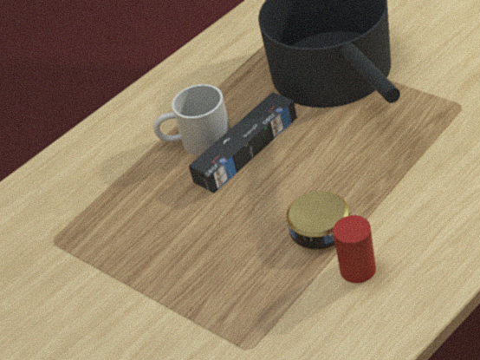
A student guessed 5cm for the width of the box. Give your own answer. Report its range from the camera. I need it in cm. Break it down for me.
Real size ≈ 5.3 cm
Opposite edges: (231, 128), (255, 155)
Size in pixels = √((255 - 231)² + (155 - 128)²) = 36 px
Focal length ≈ 1000 px
Distance = focal length × real size / size in pixels = 1000 × 5.3 / 36 = 147.2 cm
